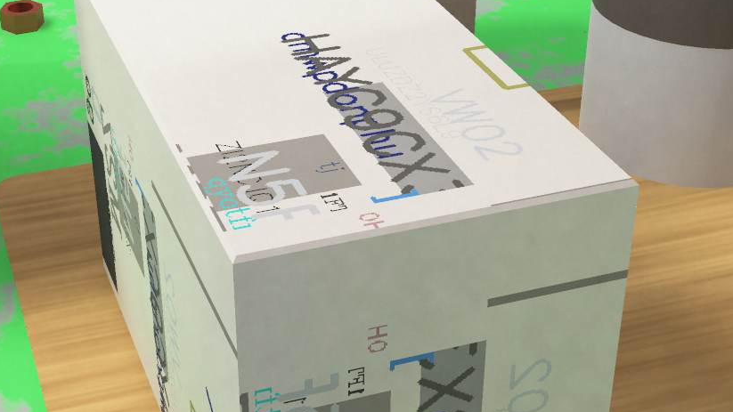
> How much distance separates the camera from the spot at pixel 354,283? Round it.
0.2 metres
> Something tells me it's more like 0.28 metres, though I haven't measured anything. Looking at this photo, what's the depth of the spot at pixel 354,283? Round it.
0.2 metres
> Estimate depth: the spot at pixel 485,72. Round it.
0.25 metres
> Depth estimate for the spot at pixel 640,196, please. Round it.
0.37 metres
